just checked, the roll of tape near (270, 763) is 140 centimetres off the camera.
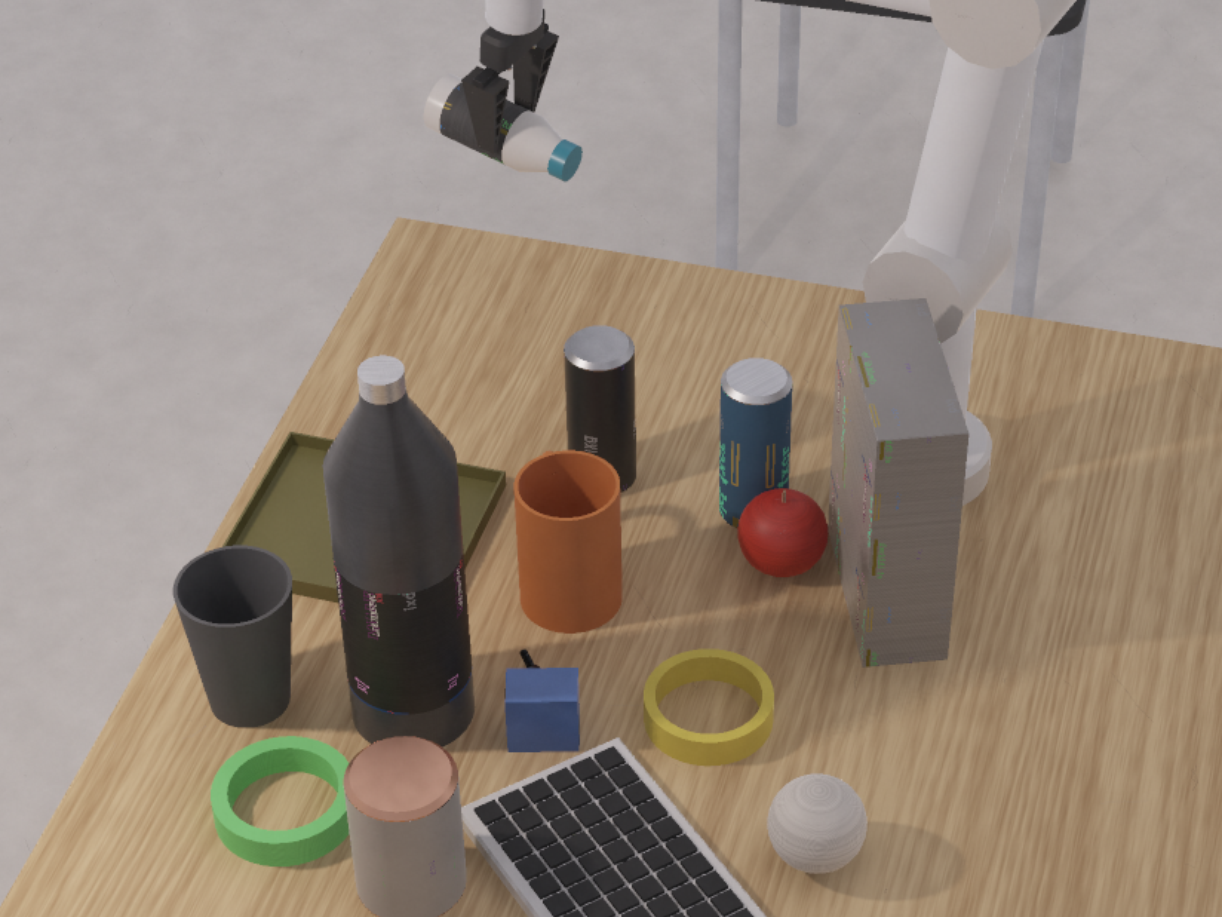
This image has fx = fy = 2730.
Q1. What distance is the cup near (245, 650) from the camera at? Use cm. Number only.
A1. 138

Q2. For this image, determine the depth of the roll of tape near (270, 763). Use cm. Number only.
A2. 140

